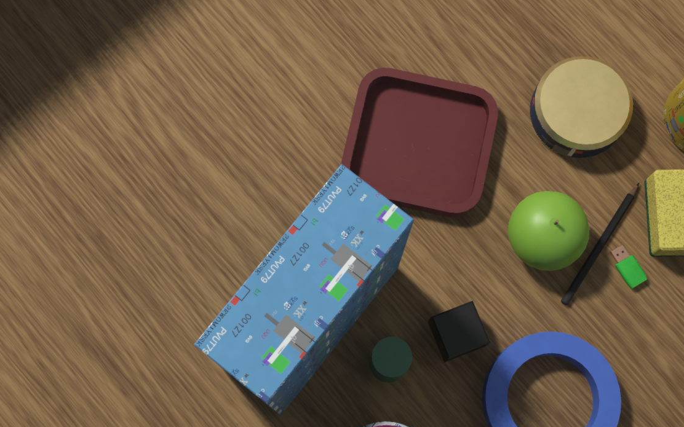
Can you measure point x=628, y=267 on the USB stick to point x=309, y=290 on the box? About 341 mm, straight-line.
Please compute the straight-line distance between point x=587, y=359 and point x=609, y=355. That's roughly 35 mm.
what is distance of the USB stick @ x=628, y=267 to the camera I'd say 1006 mm.
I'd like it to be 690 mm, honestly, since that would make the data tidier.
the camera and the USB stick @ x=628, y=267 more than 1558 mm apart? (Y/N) N.
